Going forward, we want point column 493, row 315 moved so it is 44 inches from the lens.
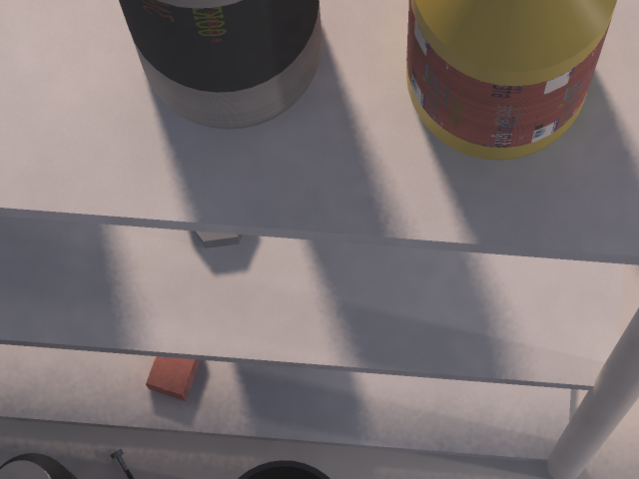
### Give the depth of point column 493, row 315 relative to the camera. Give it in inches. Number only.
35.8

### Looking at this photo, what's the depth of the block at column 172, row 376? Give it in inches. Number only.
44.8

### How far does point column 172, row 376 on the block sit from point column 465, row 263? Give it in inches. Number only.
10.8

